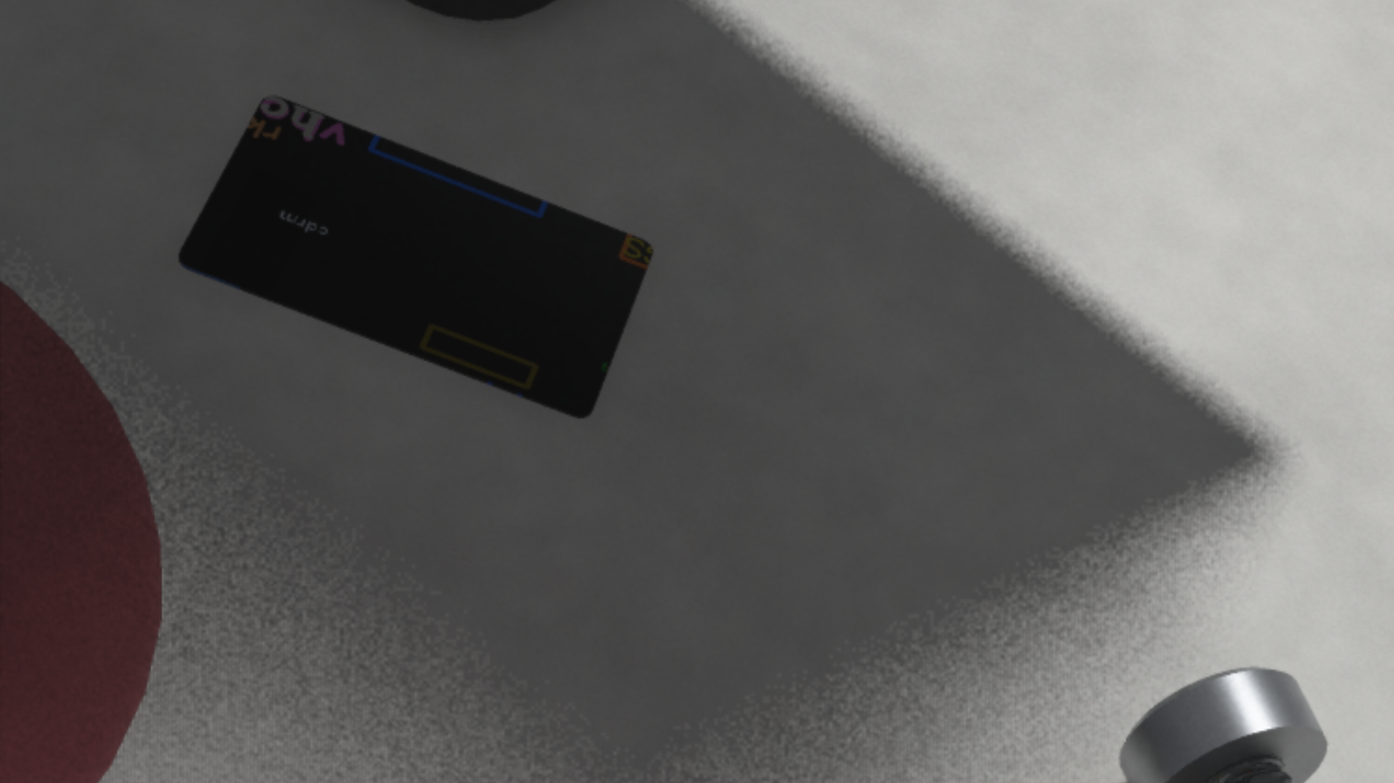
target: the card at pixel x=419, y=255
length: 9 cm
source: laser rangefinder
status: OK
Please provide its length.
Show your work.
Real size = 9.0 cm (given)
There's nothing to calculate: the length is 9.0 cm.
